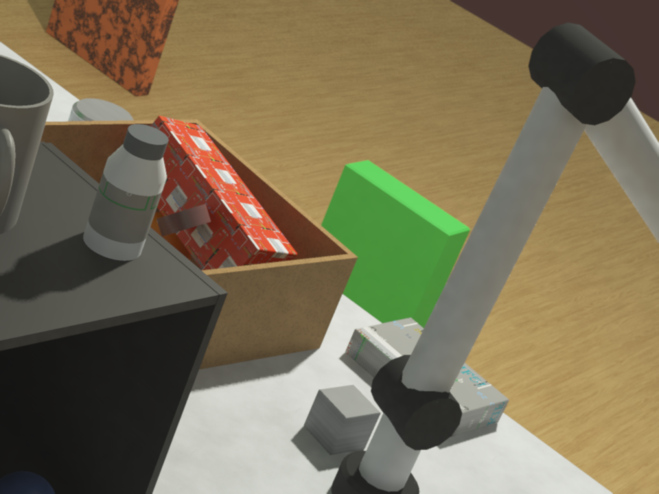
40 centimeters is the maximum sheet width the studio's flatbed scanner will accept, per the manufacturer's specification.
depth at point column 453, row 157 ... 476 centimeters.
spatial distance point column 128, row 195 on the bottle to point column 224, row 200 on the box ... 46 centimeters.
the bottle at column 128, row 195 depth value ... 100 centimeters.
